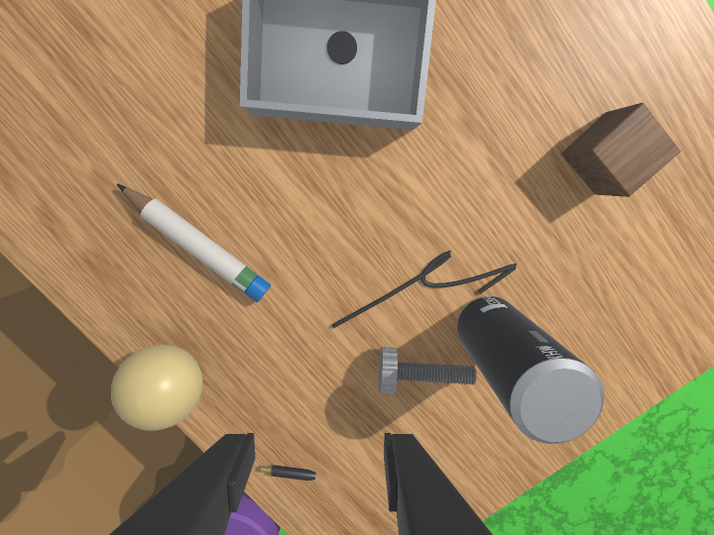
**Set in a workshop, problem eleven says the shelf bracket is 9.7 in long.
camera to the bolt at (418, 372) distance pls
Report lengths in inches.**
13.7

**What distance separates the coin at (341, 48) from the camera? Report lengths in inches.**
12.3

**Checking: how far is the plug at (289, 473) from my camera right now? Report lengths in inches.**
15.1

